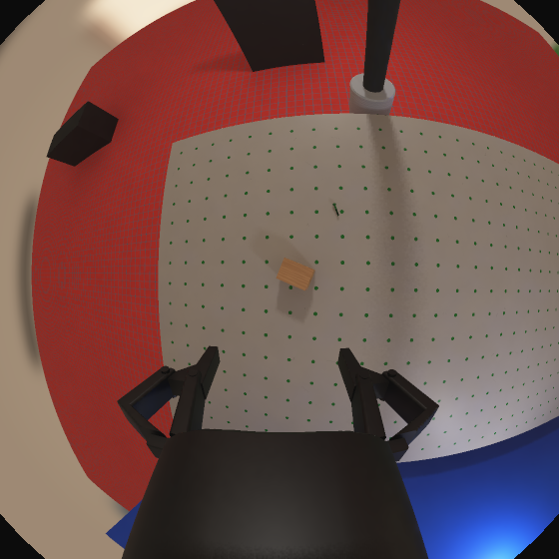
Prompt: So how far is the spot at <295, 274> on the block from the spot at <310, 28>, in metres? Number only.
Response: 1.58

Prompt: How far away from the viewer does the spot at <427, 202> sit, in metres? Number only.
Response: 0.3

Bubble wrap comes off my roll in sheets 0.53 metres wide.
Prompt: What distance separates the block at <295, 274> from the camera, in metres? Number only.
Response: 0.33

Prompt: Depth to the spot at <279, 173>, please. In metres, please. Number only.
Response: 0.36

